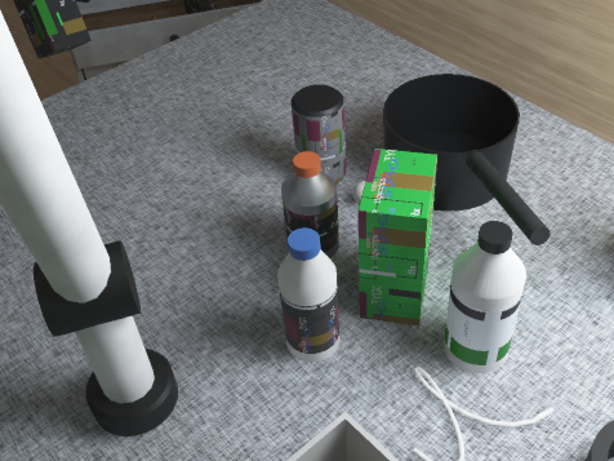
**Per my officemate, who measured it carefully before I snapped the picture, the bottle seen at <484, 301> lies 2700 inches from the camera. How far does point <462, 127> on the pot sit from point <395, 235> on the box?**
14.6 inches

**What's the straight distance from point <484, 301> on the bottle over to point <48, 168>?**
15.6 inches

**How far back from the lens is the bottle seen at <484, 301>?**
Roughly 26.1 inches. The 2700 inches figure must have the wrong number or unit.

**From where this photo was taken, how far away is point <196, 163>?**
40 inches

